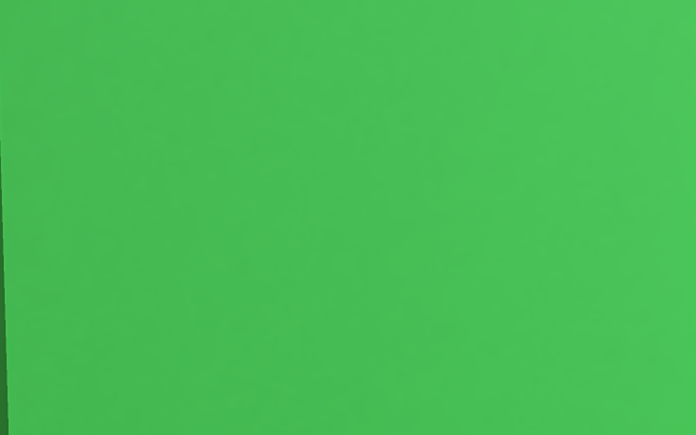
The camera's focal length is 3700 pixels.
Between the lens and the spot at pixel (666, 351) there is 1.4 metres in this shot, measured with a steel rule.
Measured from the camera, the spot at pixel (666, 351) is 1.4 metres away.
